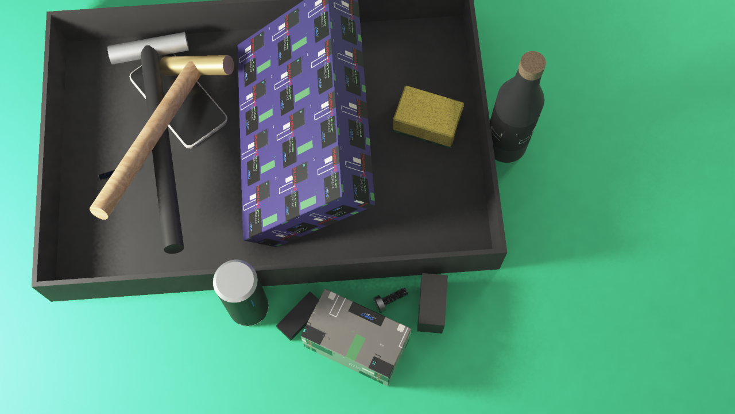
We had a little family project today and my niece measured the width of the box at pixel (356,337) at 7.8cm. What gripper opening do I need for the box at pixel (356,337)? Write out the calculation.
Physical size ≈ 7.8 cm (from the question)
There's nothing to calculate: the width is 7.8 cm.
